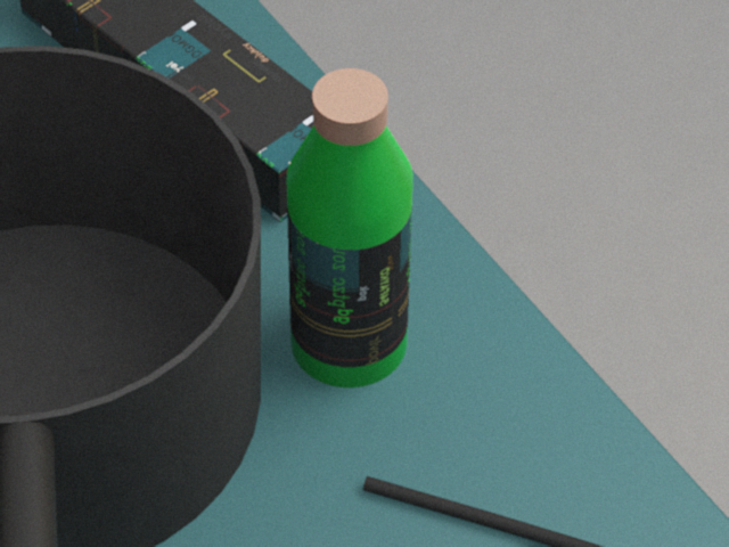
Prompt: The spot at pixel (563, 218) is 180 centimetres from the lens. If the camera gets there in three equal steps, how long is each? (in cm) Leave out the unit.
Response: 60

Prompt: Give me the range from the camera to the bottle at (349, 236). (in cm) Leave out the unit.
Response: 74.8

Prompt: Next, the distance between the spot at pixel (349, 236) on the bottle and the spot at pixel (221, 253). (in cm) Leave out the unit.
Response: 7.9

